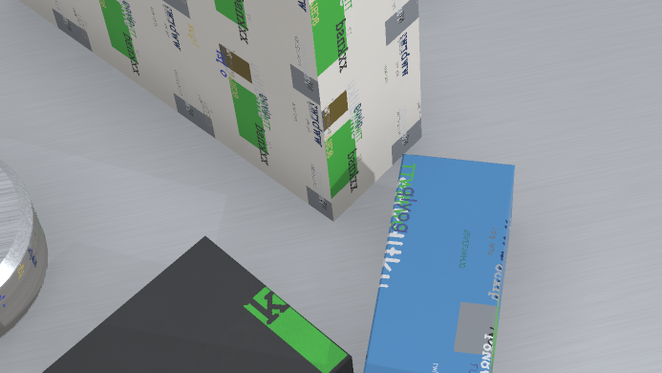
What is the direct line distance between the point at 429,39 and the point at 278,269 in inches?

5.2 inches

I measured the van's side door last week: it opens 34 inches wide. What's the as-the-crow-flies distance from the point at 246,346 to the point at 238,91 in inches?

4.1 inches

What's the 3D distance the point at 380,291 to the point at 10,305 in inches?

5.6 inches

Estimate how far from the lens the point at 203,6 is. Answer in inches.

22 inches

